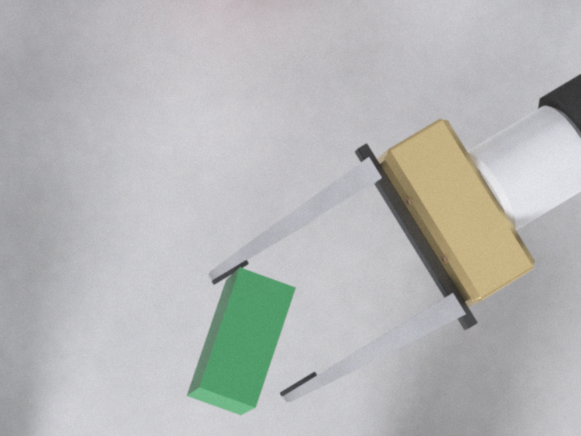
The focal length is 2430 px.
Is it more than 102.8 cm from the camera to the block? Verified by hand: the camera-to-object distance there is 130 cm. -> yes
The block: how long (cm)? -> 7.6 cm
